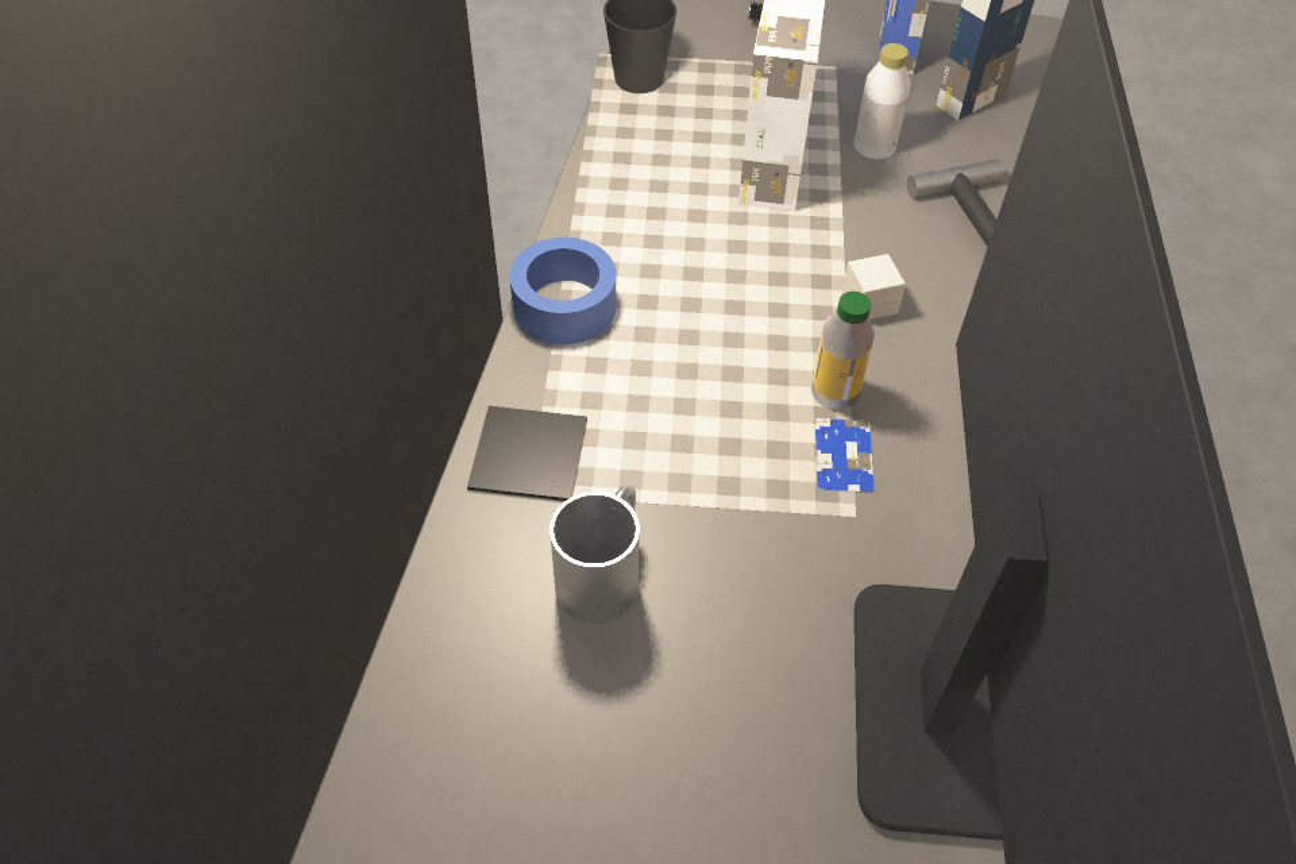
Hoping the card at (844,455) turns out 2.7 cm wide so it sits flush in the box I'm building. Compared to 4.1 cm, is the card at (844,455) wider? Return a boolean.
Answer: True
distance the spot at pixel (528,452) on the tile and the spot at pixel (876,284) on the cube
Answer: 40.4 cm
